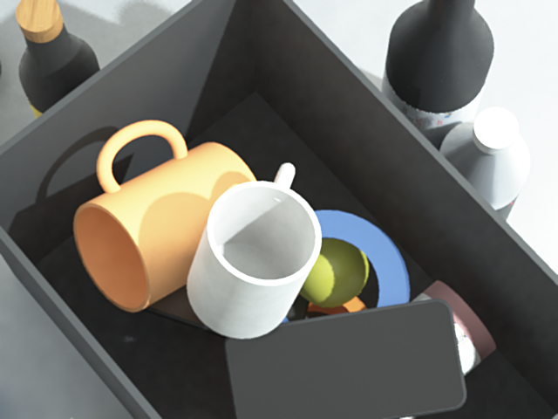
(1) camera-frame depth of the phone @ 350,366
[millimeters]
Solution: 962 mm
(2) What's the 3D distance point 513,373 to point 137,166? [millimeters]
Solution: 345 mm
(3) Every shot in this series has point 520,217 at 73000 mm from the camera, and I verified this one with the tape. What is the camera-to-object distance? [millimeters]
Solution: About 1149 mm, going by the photo. Is 73000 mm a typo?
